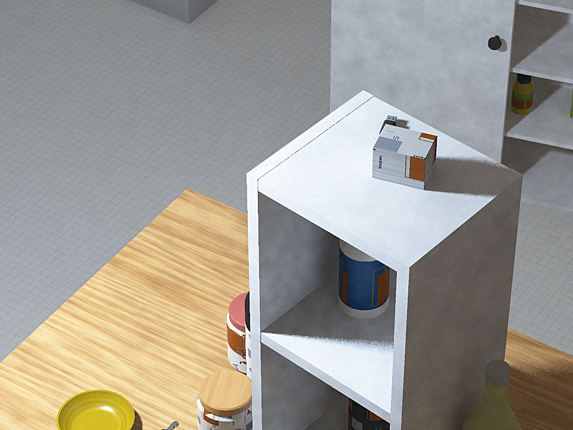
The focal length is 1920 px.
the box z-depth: 2.2 meters
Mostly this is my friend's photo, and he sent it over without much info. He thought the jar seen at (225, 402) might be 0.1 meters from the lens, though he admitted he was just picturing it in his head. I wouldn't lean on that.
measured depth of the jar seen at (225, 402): 2.6 meters
